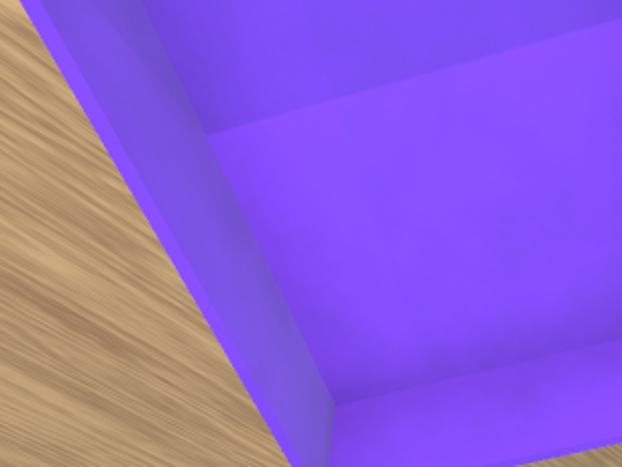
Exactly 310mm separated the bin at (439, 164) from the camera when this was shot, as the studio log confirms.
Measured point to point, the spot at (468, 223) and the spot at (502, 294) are 58mm apart.
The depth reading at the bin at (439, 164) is 310mm.
